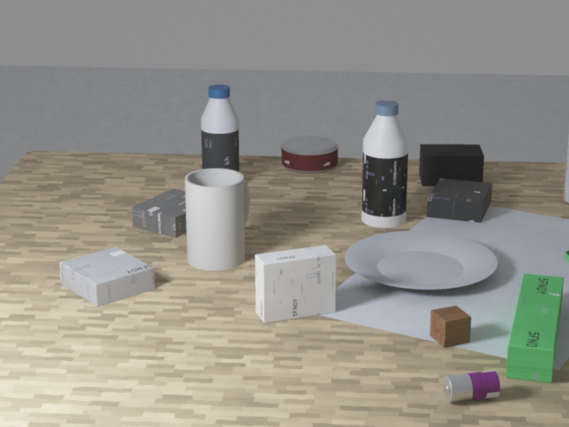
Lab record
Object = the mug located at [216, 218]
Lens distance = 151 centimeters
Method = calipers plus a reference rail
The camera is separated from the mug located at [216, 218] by 151 centimeters.
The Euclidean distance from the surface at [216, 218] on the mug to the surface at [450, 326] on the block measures 33 centimeters.
